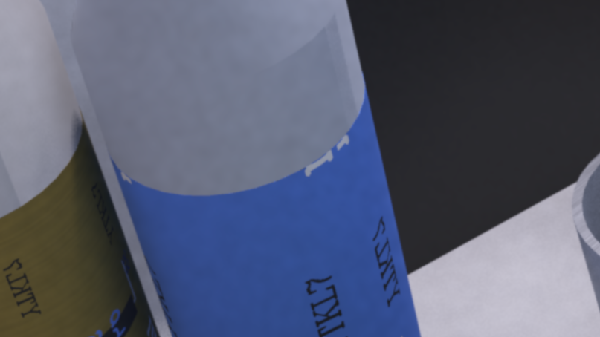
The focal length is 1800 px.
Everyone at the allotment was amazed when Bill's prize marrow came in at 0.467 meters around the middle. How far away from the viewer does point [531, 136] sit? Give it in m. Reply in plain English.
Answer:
The depth of point [531, 136] is 0.663 meters.
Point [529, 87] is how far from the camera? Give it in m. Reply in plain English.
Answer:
Along the camera's viewing axis, point [529, 87] is 0.65 meters out.
